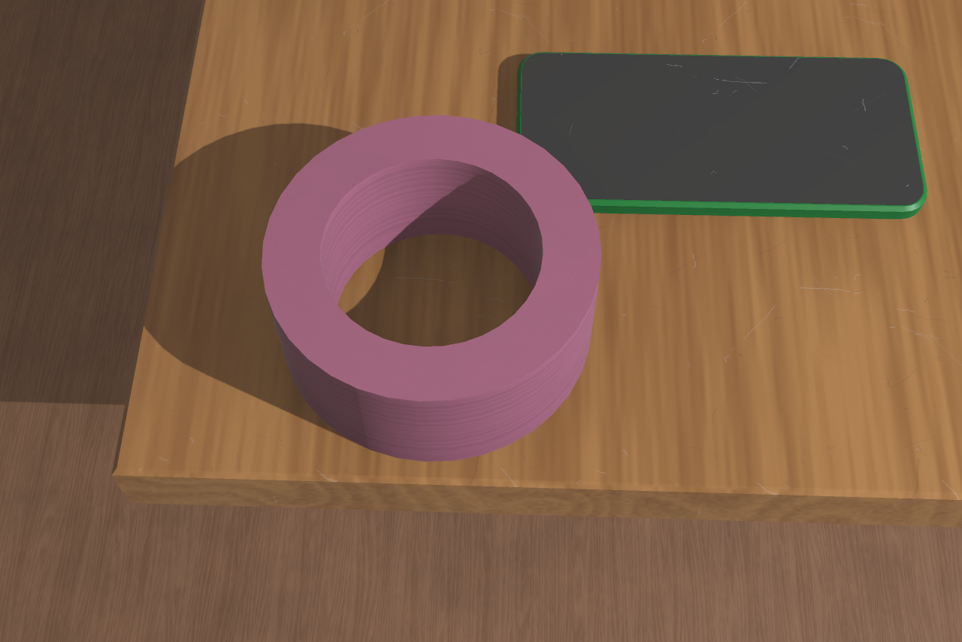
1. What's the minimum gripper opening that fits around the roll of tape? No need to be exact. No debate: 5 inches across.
The stated value is 5 inches.
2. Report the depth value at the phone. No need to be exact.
The camera is 22 inches from the phone.
